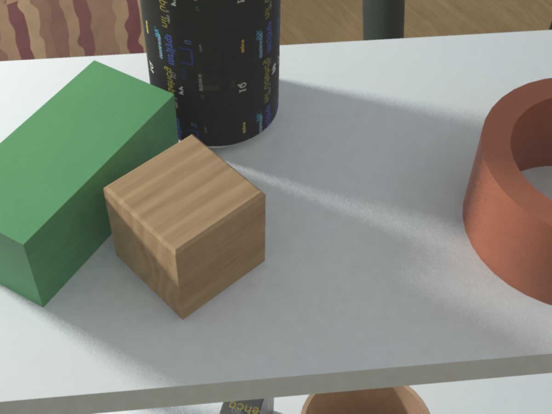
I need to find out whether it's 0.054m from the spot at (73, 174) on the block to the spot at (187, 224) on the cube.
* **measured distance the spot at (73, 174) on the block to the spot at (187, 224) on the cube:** 0.06m.
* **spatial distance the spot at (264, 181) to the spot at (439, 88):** 0.118m.
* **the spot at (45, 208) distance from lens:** 0.372m.
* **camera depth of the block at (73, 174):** 0.385m.
